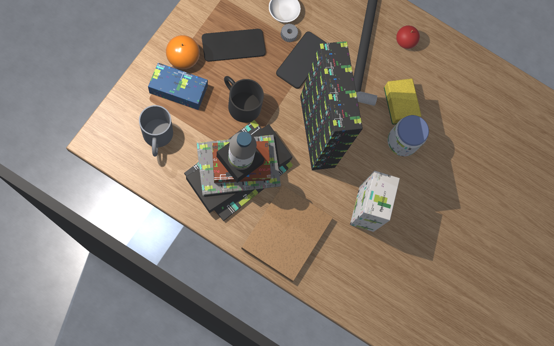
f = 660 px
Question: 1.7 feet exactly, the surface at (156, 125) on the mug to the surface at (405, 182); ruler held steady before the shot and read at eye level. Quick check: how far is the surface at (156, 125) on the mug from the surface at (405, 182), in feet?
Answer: 1.7 feet

